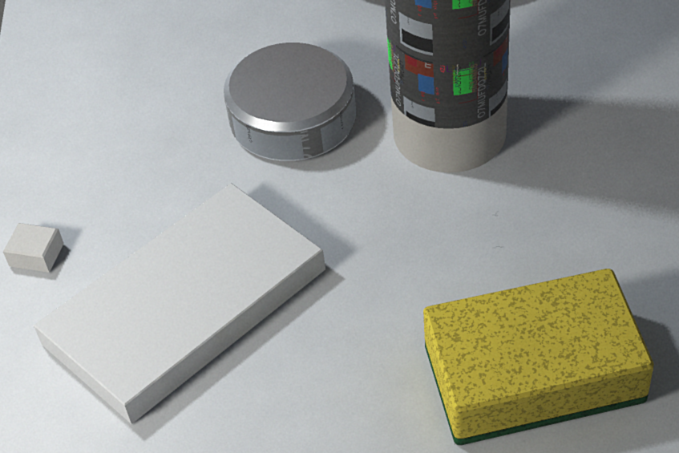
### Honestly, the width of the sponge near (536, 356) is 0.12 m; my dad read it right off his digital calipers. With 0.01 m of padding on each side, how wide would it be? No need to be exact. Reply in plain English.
That would be 0.14 m.

